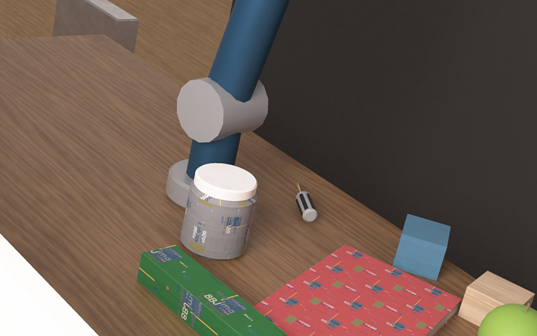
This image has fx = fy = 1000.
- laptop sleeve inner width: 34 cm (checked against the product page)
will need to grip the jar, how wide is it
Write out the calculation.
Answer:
Distance ≈ 121.2 cm
Edges: (186, 205), (252, 218)
Span in pixels = sqrt((252 - 186)^2 + (218 - 205)^2) = 67 px
Physical span = distance * span in pixels / focal length = 121.2 * 67 / 1000 = 8.1 cm
